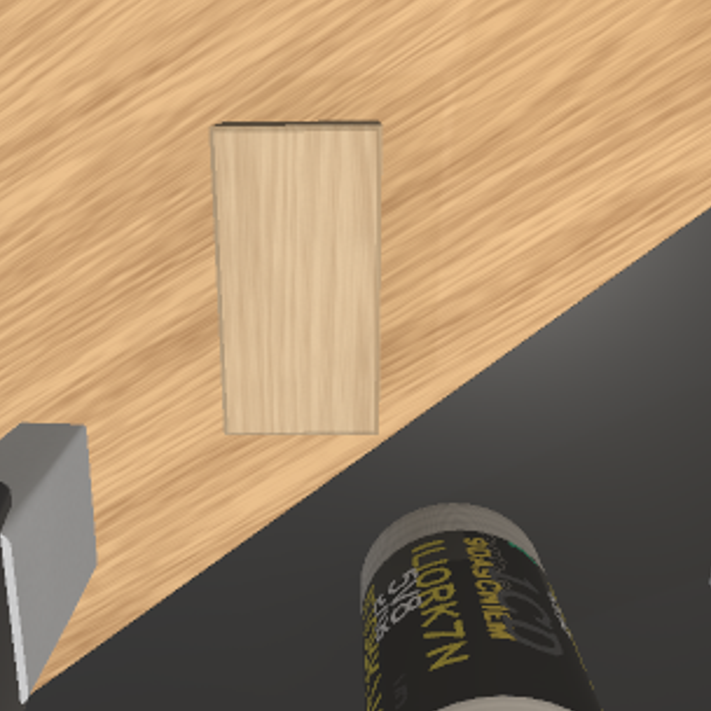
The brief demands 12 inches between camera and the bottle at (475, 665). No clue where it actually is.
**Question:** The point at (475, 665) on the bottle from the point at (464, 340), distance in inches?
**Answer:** 3.3 inches

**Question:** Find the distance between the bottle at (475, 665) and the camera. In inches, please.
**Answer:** 6.9 inches

